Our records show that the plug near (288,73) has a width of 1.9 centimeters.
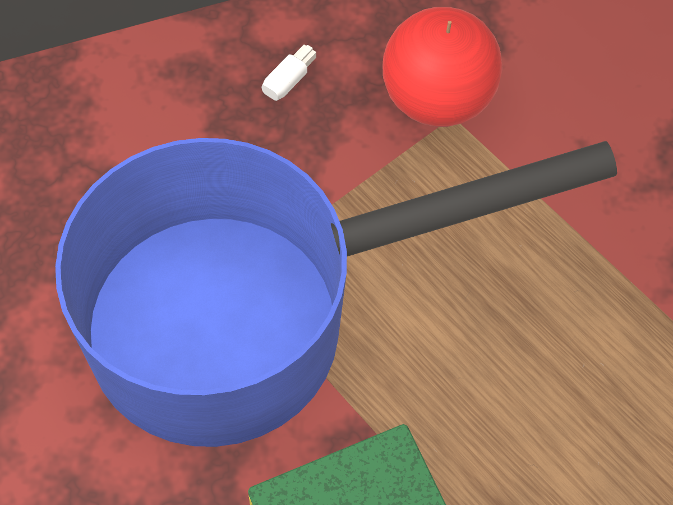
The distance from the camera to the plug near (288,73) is 83.8 centimeters.
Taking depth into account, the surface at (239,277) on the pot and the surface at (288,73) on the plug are 16.5 centimeters apart.
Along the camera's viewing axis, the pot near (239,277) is 76.9 centimeters out.
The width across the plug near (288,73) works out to 1.9 centimeters.
